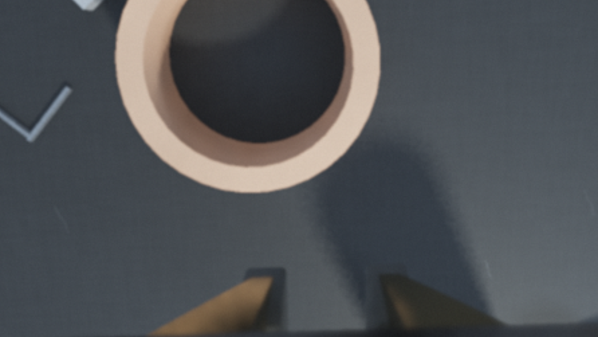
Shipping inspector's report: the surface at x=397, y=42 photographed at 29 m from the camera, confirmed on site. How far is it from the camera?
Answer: That 29 m doesn't fit this picture. I'd estimate 28.6cm.
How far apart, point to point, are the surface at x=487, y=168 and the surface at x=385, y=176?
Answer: About 4.6cm
